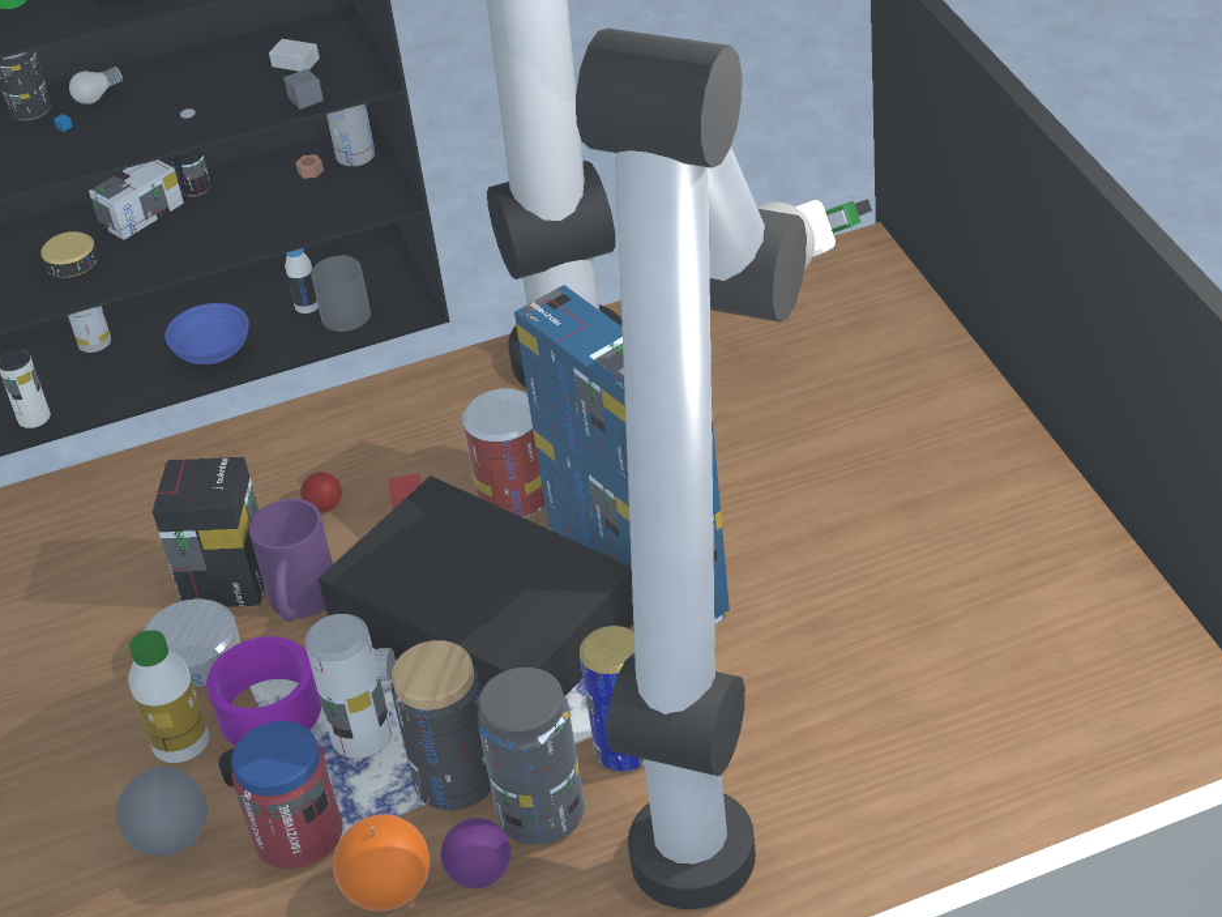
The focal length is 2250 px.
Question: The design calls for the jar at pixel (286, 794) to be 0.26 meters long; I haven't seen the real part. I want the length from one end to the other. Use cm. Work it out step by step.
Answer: Distance from the camera ≈ 184.2 cm
Edges: (265, 724), (306, 865)
Apparent span = √((306 - 265)² + (865 - 724)²) = 147 px
Physical span = distance from the camera × apparent span / focal length = 184.2 × 147 / 2250 = 12.0 cm
